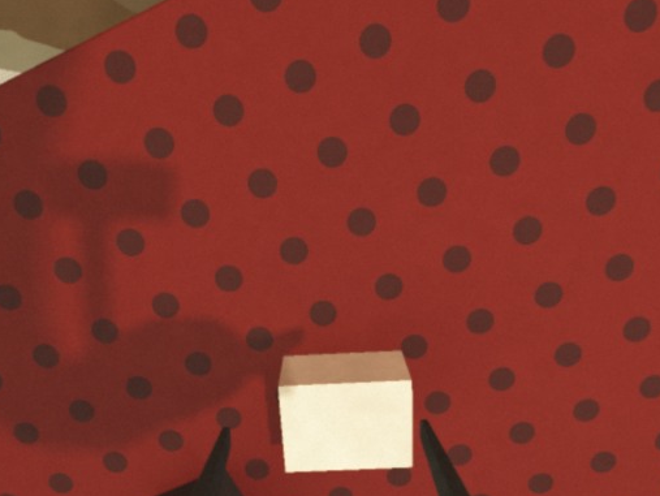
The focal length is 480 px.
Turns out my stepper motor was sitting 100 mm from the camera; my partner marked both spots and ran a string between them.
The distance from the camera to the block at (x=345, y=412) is 272 mm.
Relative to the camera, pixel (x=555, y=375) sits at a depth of 309 mm.
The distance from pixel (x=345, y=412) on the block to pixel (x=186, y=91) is 200 mm.
